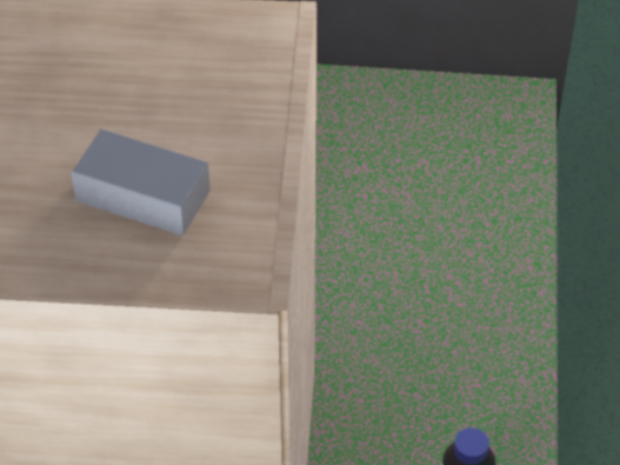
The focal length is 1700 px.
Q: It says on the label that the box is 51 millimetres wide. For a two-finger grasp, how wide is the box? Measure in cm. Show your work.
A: True size ~ 5.1 cm (your figure)
Answer: 5.1 cm
